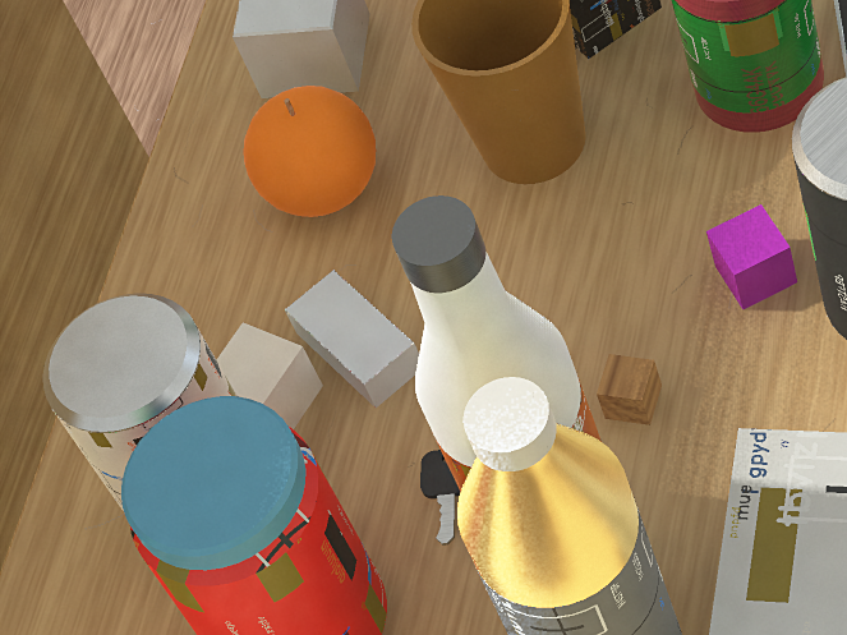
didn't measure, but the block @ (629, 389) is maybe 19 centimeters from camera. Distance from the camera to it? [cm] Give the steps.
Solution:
Real span ~ 2.6 cm
Opposite edges: (599, 385), (658, 393)
Apparent span = sqrt((658 - 599)**2 + (393 - 385)**2) = 60 px
Focal length ~ 2440 px
Depth = focal length * real span / apparent span = 2440 * 2.6 / 60 = 105.7 cm
